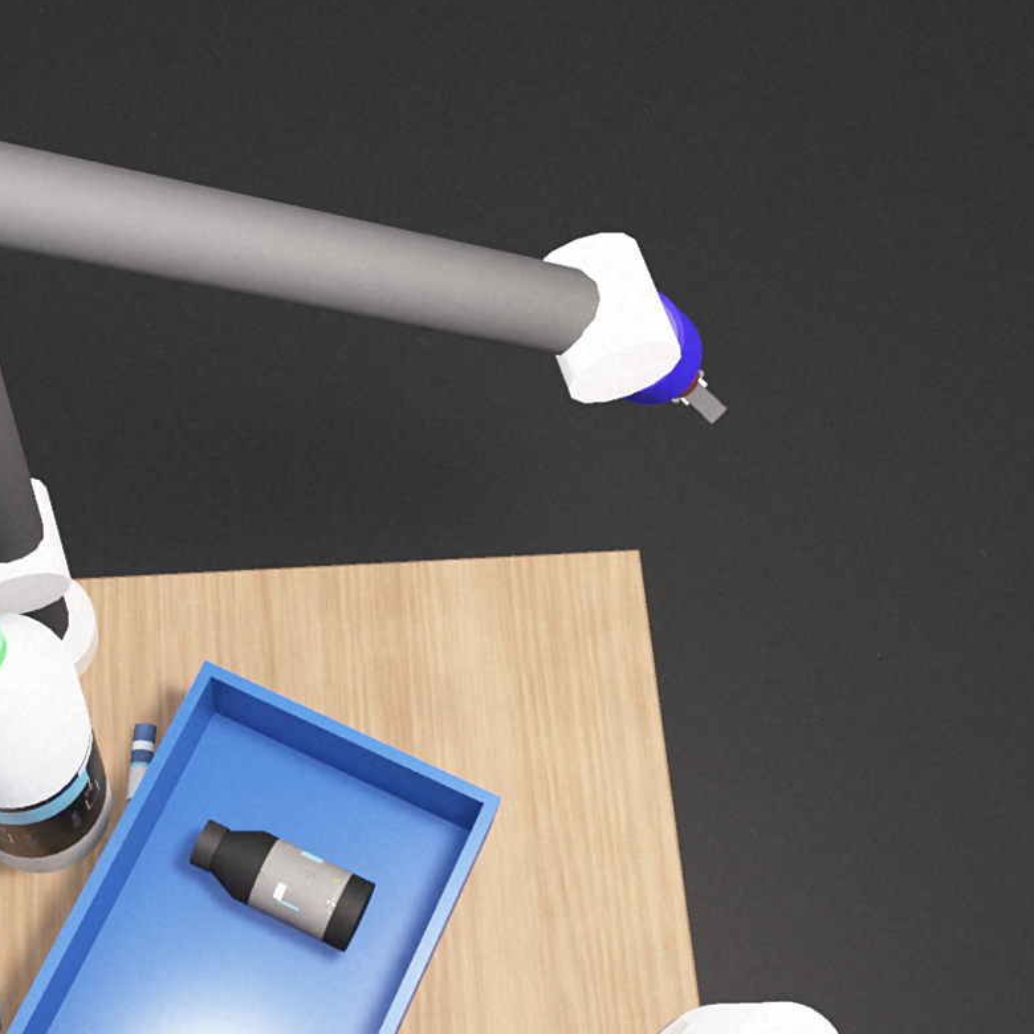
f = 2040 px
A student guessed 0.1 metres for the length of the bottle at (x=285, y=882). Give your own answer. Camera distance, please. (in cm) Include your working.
Actual size: about 11.0 cm
Edge pixels: (198, 840), (360, 918)
Apparent size = sqrt((360 - 198)^2 + (918 - 840)^2) = 180 px
Depth = focal length * actual size / apparent size = 2040 * 11.0 / 180 = 124.7 cm
